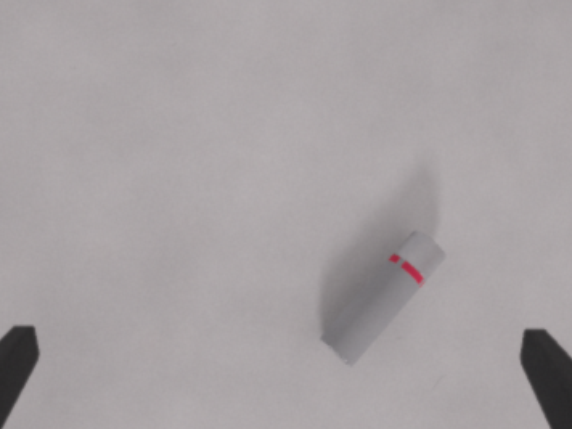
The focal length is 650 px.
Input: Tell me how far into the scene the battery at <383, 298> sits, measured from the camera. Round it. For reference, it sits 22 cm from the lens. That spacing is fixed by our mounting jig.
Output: 22 cm
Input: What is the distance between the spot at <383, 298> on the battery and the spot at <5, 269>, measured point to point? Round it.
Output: 13 cm
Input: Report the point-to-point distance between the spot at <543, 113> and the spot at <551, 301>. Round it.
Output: 7 cm
